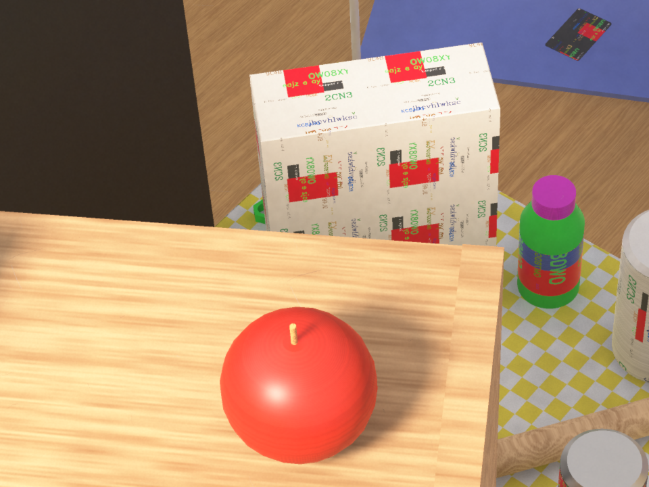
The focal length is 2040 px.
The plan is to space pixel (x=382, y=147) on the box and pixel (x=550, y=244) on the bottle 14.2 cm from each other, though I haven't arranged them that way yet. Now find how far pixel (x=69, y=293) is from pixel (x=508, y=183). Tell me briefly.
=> Somewhere around 179.1 cm.
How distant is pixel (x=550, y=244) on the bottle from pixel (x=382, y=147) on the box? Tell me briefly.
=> roughly 16.3 cm
